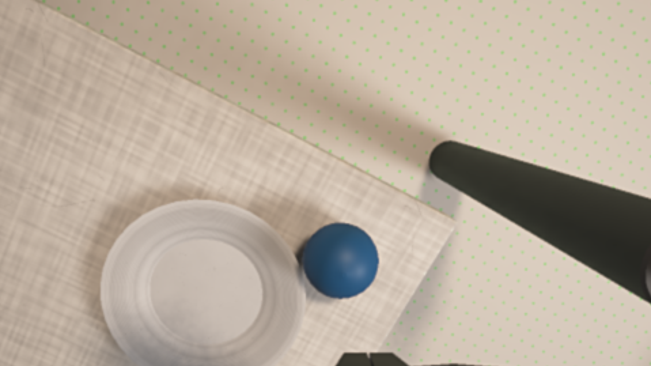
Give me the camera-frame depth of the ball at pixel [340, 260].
Roughly 34.6 centimeters from the viewpoint.
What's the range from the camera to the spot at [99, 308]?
Depth: 40.4 centimeters.
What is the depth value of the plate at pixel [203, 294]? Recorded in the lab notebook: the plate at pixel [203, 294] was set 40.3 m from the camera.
About 40.3 centimeters, going by the photo. Is 40.3 m a typo?
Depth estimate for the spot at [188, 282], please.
About 40 centimeters from the camera.
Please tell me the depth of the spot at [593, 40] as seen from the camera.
Maybe 101.6 centimeters.
